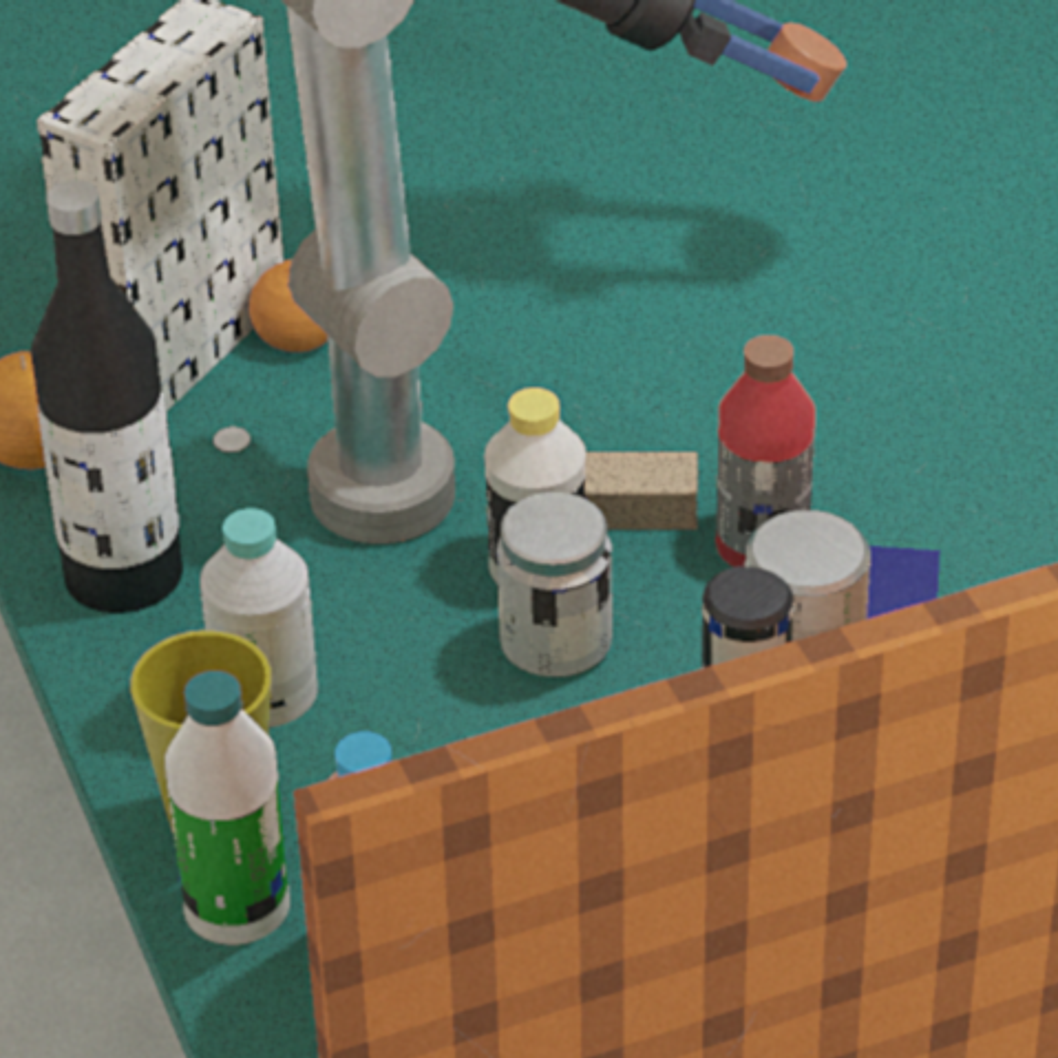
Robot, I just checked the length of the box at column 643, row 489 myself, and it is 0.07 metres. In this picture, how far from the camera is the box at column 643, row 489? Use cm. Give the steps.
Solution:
Real span ≈ 7.0 cm (from the question)
Edges: (586, 491), (696, 491)
Span in pixels = 696 − 586 = 110 px
Focal length ≈ 3560 px
Distance = focal length × real span / span in pixels = 3560 × 7.0 / 110 = 226.5 cm
